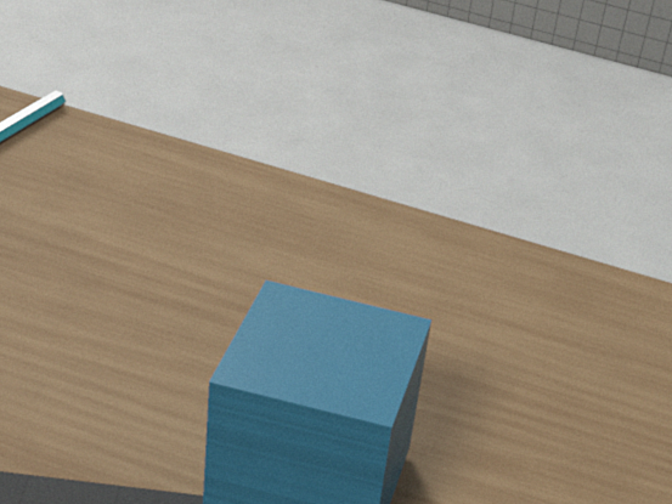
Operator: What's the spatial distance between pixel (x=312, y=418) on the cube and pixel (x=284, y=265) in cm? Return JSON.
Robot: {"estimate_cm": 9.9}
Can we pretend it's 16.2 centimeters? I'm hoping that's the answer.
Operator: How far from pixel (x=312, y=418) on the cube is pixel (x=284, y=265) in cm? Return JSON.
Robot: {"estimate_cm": 9.9}
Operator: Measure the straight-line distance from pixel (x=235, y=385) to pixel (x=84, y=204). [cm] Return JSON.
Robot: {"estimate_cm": 12.1}
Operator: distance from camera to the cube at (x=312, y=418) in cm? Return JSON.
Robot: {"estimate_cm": 24.6}
